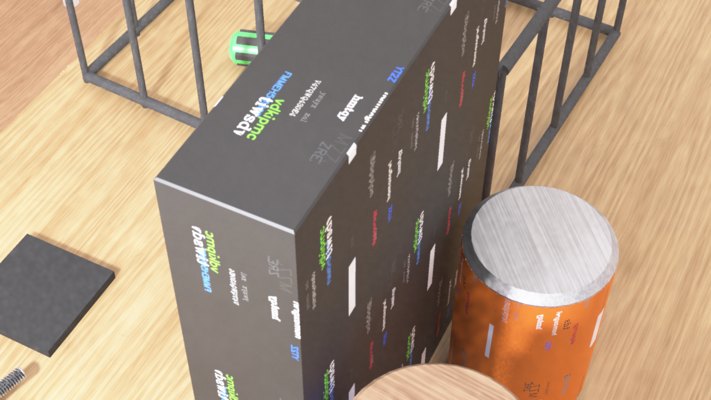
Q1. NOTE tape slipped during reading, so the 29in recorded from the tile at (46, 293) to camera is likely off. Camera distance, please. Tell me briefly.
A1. The tile at (46, 293) has a depth from the camera of 26in.

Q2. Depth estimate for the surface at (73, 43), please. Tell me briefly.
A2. The depth of the surface at (73, 43) is 81in.

